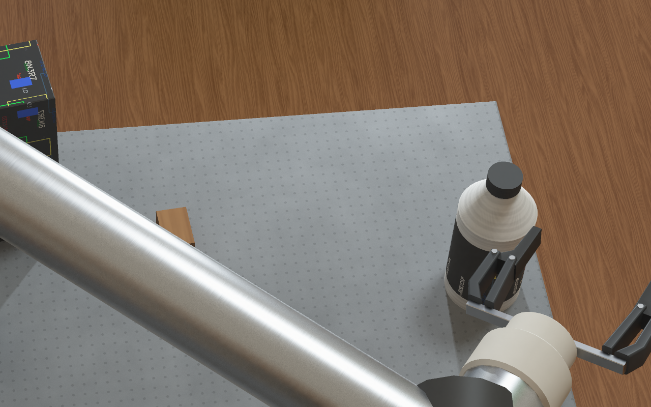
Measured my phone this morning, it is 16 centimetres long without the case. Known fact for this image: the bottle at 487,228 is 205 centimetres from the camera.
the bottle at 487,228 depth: 205 centimetres.
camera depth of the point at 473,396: 169 centimetres.
